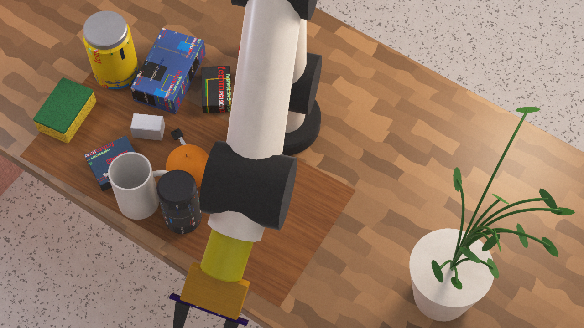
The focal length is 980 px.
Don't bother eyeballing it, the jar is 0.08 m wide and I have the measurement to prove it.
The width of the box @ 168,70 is 0.09 m.
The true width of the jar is 0.08 m.
